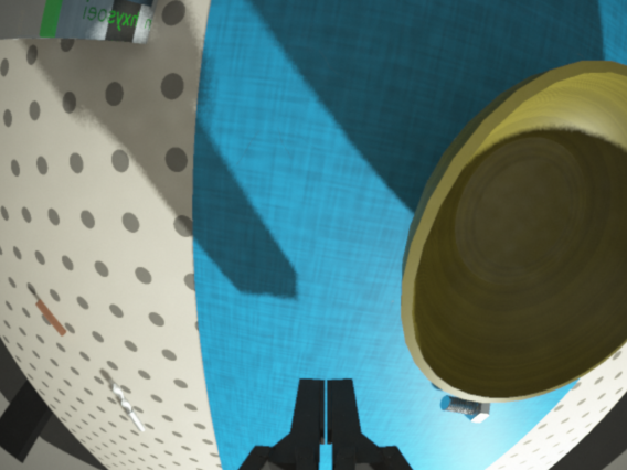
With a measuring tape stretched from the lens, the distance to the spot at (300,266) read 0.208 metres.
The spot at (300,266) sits 0.208 metres from the camera.
